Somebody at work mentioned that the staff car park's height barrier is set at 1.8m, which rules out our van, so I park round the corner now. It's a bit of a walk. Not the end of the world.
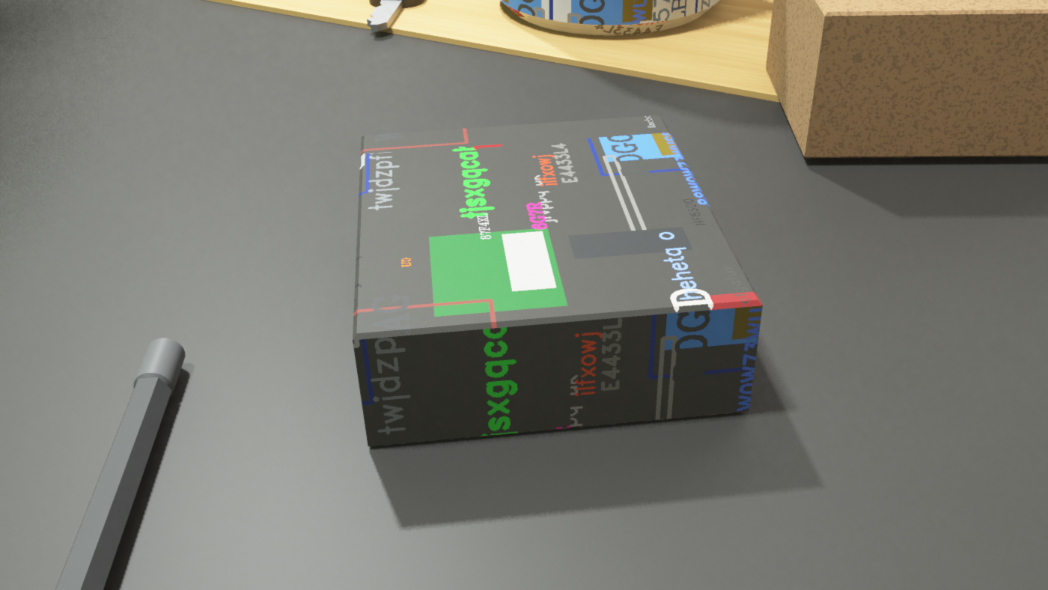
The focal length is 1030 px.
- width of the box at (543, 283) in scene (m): 0.073
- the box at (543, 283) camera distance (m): 0.193
